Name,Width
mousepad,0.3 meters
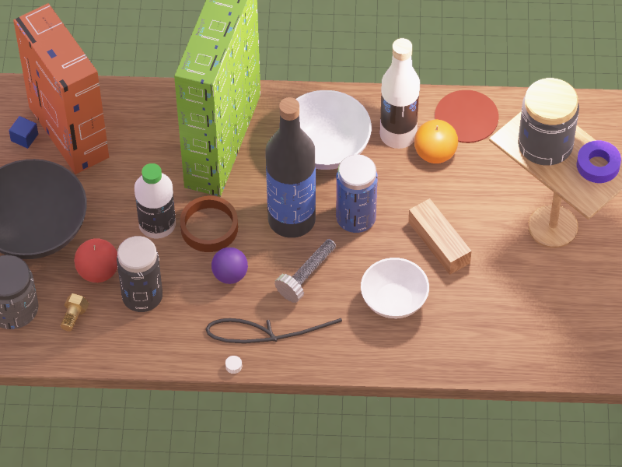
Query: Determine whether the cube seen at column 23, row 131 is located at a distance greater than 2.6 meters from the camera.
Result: Yes
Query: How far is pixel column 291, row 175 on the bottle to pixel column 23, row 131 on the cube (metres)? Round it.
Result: ~0.5 meters
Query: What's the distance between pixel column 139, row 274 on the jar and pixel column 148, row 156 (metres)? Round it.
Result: ~0.3 meters
